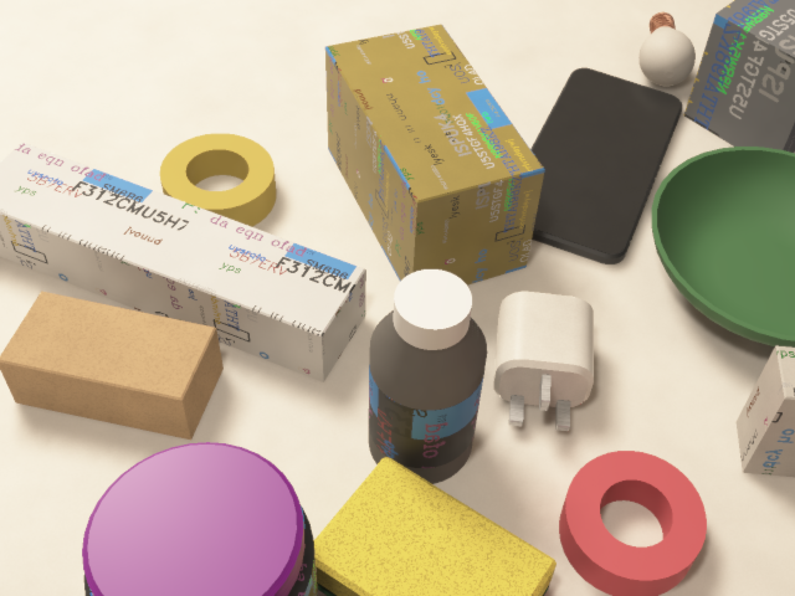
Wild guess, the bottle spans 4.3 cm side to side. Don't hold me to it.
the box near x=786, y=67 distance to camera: 57.3 cm
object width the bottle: 4.6 cm
